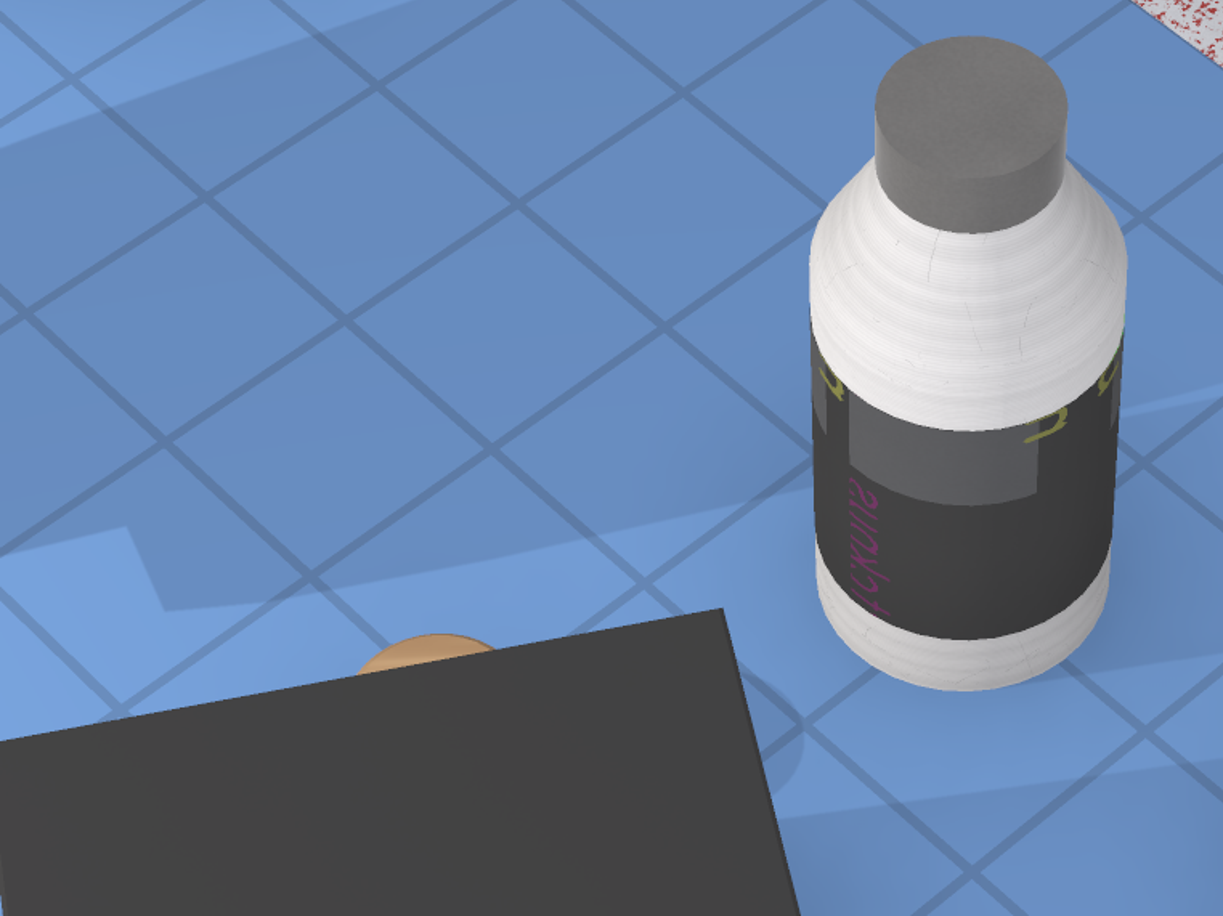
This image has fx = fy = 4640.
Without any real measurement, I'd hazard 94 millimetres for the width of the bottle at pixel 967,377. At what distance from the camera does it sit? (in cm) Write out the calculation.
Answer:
True size ≈ 5.0 cm
Edges: (811, 356), (1121, 370)
Size in the image = sqrt((1121 - 811)^2 + (370 - 356)^2) = 310 px
Depth = focal length * true size / size in the image = 4640 * 5.0 / 310 = 74.8 cm
